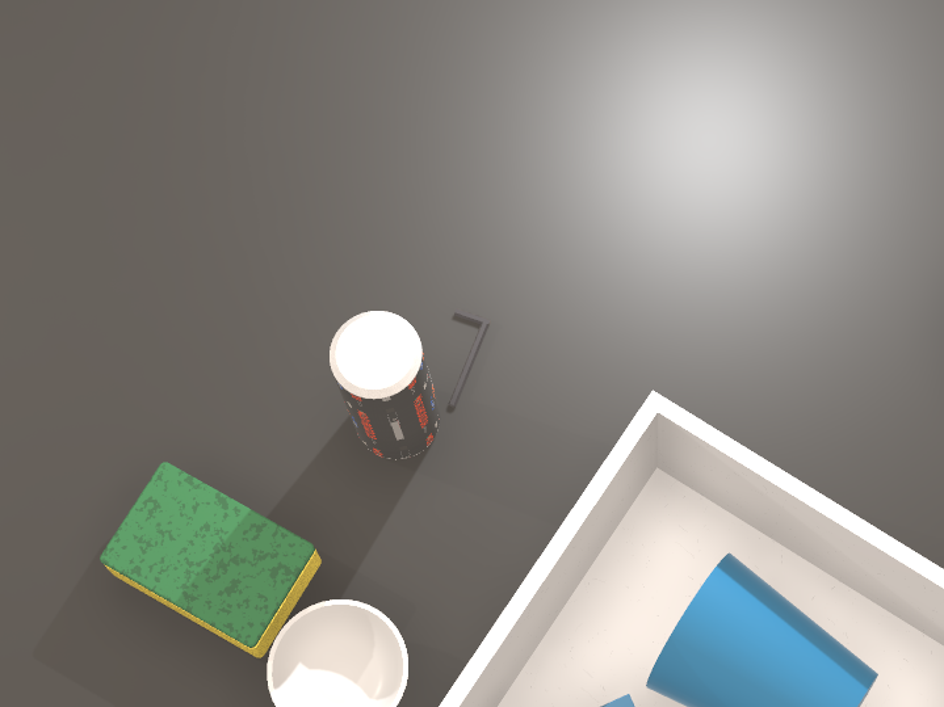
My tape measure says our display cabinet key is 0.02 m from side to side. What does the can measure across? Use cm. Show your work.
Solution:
Distance from the camera: about 135.7 cm
Endpoints: (344, 399), (429, 371)
Span in the image = sqrt((429 - 344)^2 + (399 - 371)^2) = 89 px
Focal length: about 2380 px
Real span = distance from the camera * span in the image / focal length = 135.7 * 89 / 2380 = 5.1 cm
